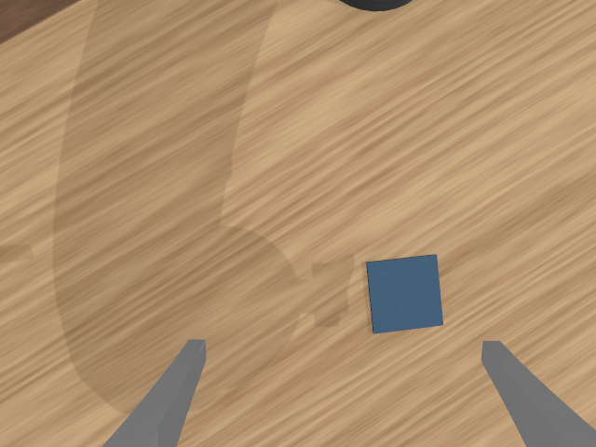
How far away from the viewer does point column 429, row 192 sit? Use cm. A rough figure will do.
34
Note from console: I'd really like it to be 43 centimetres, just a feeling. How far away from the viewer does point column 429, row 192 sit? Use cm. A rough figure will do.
34
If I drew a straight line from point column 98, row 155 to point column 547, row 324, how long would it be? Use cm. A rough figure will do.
32
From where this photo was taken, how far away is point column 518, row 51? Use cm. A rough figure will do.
34
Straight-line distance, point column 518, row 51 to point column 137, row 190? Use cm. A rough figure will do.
27
